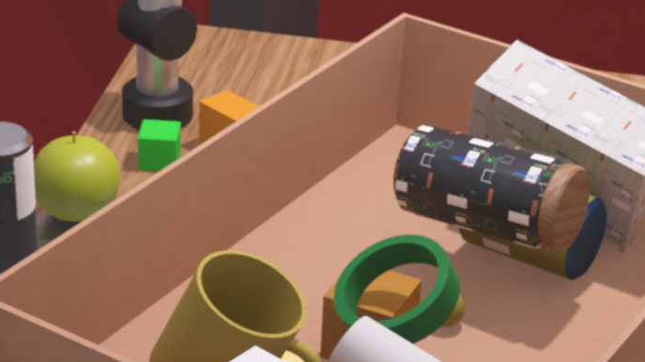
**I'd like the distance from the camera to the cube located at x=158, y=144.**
Maybe 157 centimetres.

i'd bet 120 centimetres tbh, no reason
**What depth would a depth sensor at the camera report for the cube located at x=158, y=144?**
Its depth is about 157 centimetres.

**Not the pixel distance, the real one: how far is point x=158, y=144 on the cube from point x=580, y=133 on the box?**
About 40 centimetres, straight-line.

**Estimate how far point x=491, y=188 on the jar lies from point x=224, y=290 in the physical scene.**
My estimate is 26 centimetres.

